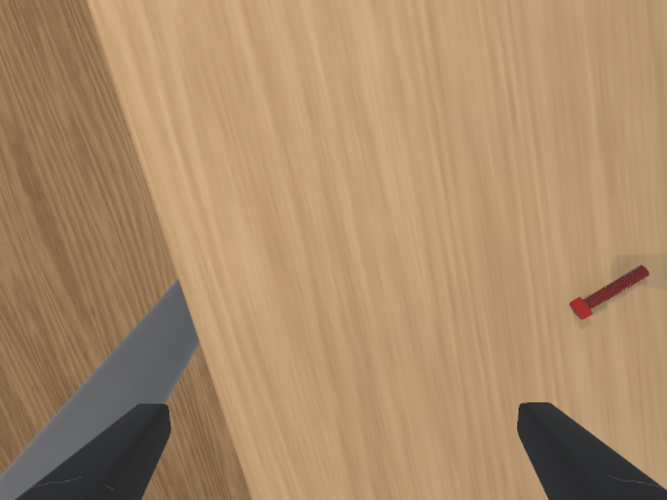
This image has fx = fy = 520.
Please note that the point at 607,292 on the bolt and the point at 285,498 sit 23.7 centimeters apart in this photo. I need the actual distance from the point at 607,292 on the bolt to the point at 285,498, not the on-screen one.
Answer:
23.7 centimeters.
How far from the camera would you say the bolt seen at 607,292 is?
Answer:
29.3 centimeters.
